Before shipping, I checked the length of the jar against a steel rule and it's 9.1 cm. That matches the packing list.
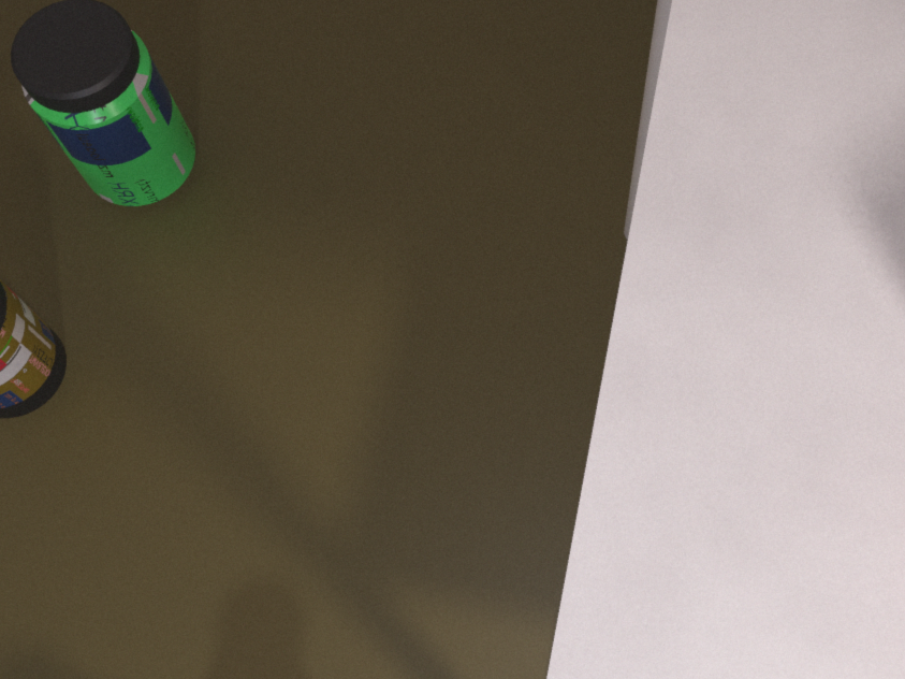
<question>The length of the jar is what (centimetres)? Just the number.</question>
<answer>9.1</answer>
